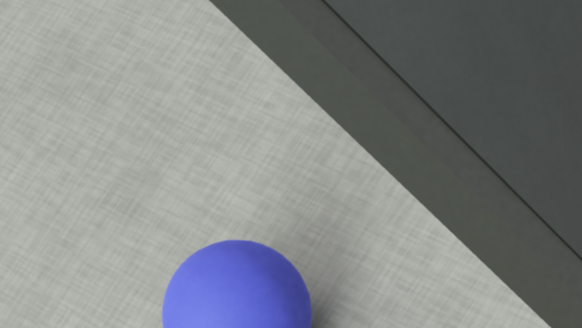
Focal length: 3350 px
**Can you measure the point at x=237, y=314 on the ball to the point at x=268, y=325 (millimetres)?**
Approx. 8 mm.

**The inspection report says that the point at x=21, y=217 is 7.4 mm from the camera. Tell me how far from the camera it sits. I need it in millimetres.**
Roughly 916 mm. The 7.4 mm figure must have the wrong number or unit.

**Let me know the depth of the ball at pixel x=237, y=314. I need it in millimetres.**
Approx. 808 mm.

